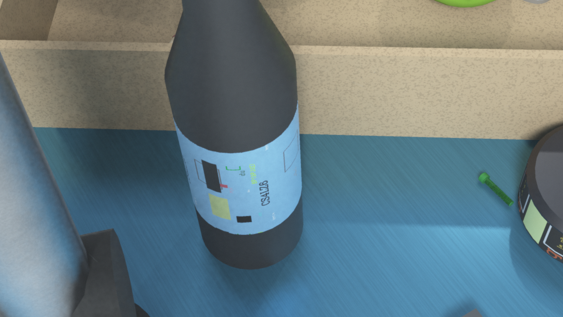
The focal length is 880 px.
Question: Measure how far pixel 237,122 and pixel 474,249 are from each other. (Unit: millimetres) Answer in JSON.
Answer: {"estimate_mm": 184}

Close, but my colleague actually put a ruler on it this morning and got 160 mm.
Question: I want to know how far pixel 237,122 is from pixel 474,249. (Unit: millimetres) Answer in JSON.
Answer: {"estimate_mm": 160}

